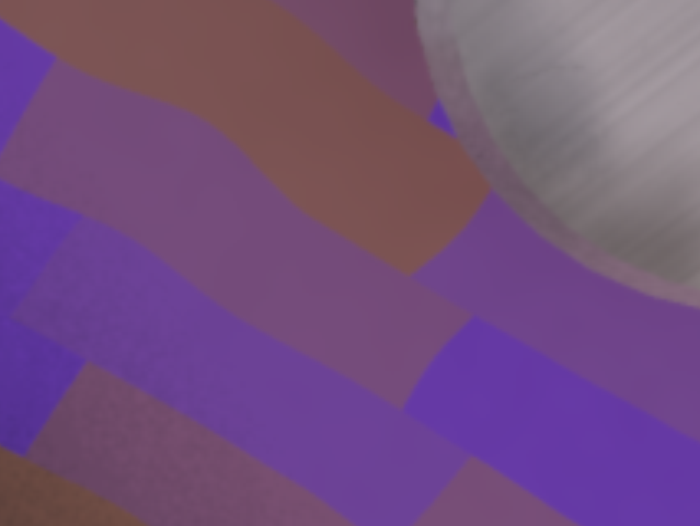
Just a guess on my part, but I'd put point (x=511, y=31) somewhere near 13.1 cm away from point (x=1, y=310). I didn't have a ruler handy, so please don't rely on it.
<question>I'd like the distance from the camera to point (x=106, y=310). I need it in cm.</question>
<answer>About 19.9 cm</answer>
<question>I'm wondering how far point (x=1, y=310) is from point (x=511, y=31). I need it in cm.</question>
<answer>About 9.6 cm</answer>
